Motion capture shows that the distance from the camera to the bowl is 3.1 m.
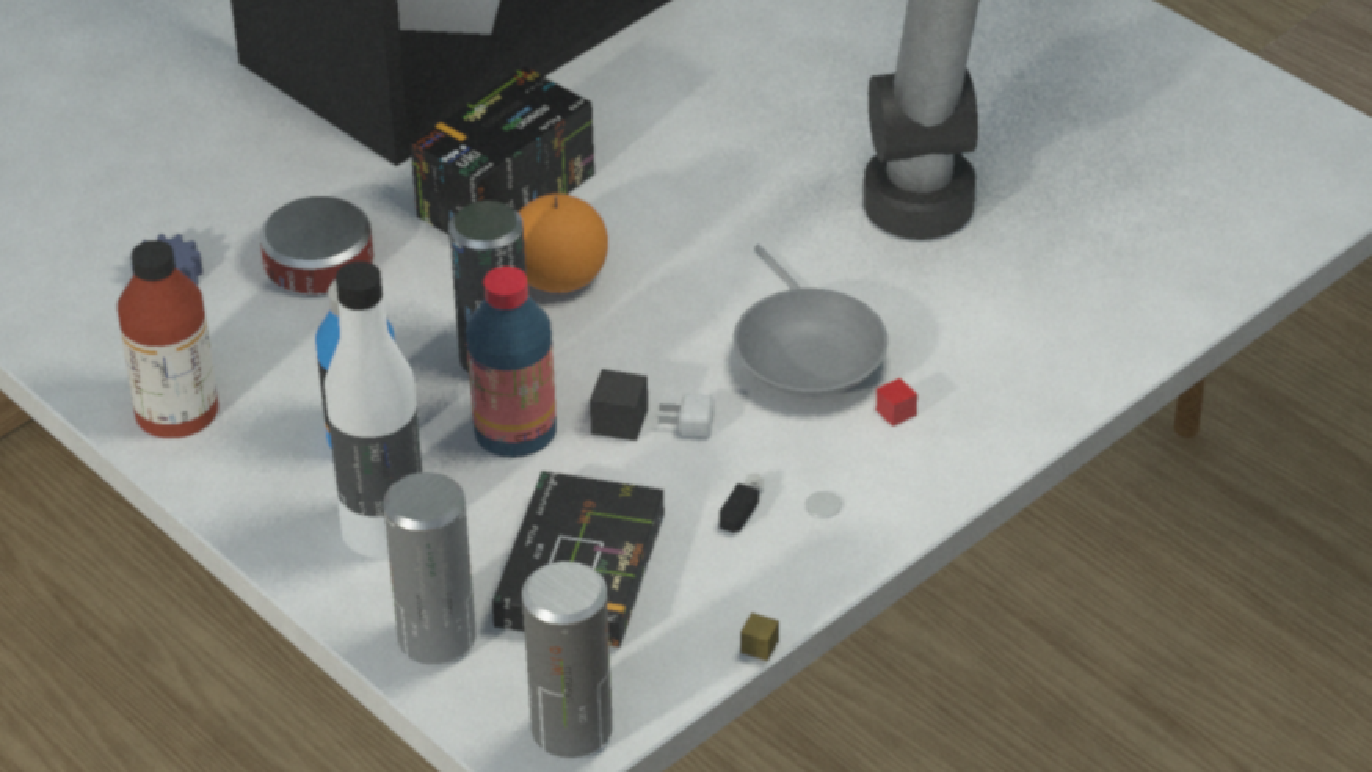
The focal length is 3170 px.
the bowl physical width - 0.15 m
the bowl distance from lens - 3.1 m
